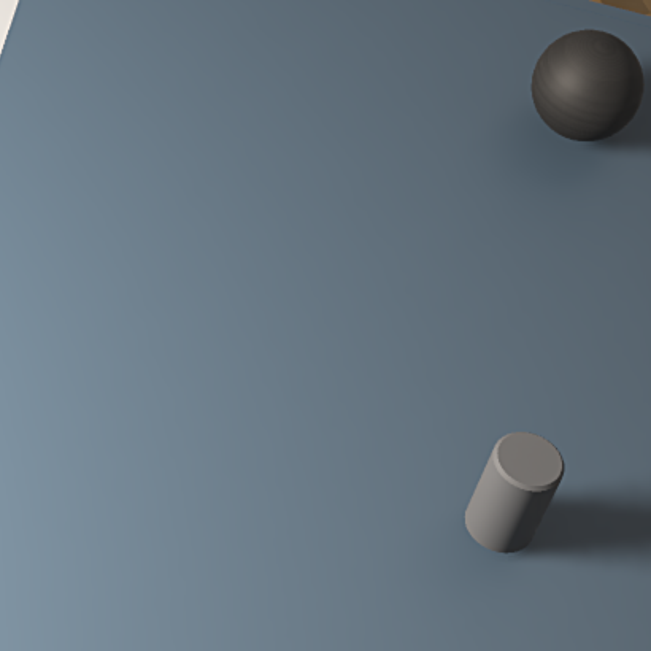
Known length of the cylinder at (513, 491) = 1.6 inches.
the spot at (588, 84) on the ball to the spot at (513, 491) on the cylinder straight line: 7.5 inches
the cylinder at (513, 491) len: 1.6 inches
